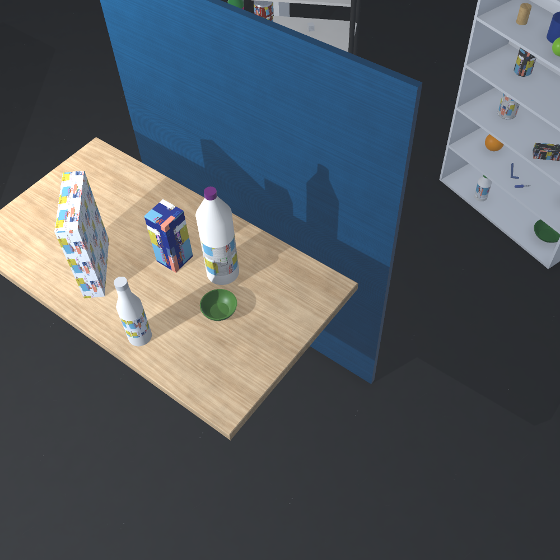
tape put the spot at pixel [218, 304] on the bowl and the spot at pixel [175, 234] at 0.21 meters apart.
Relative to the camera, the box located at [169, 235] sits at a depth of 1.72 meters.
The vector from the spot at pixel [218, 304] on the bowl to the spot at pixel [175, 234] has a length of 0.21 meters.
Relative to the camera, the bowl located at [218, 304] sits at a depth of 1.76 meters.
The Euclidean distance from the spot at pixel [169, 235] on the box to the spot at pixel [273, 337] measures 0.36 meters.
